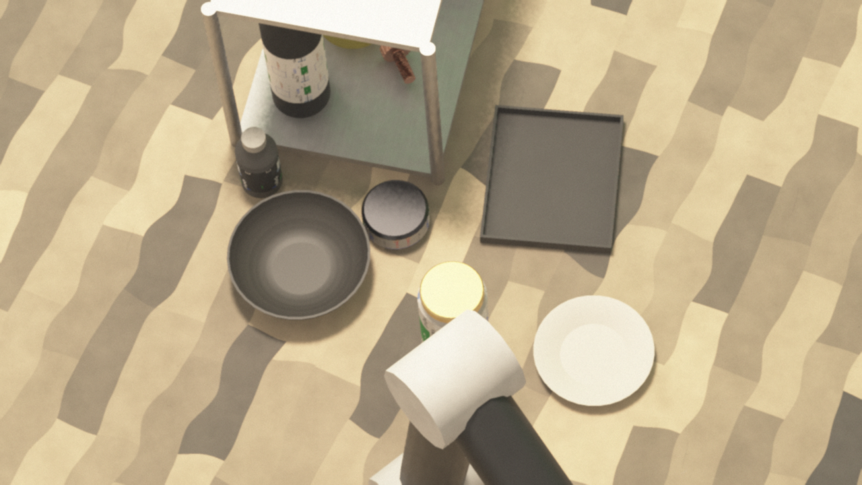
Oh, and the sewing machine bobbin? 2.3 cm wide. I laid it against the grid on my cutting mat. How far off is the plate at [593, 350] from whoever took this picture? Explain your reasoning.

Real size: about 14.7 cm
Endpoints: (533, 350), (653, 350)
Size in the image = 653 - 533 = 120 px
Focal length: about 2770 px
Depth = focal length * real size / size in the image = 2770 * 14.7 / 120 = 339.3 cm
